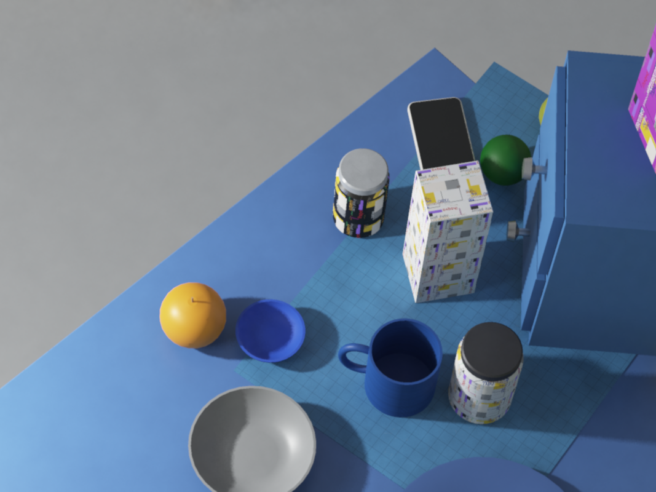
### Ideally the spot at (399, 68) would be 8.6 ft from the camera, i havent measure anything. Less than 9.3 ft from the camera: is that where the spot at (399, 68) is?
Nope.

